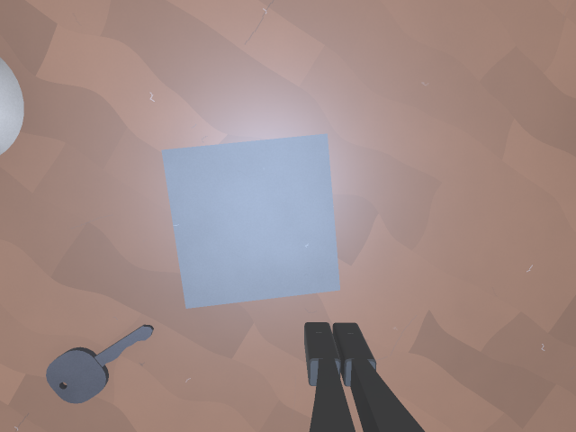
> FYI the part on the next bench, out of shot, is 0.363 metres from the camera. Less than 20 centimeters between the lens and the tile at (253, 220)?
yes
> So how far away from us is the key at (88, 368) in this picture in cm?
16.6
